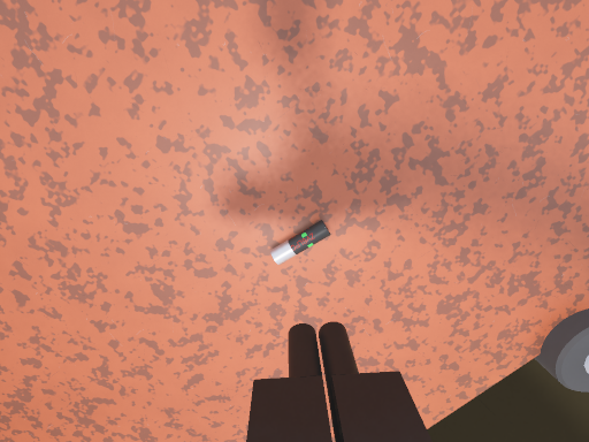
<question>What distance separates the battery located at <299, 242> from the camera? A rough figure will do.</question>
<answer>22 centimetres</answer>
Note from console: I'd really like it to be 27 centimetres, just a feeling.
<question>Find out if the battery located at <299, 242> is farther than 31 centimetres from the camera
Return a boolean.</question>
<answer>False</answer>
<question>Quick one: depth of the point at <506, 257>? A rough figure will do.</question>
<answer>25 centimetres</answer>
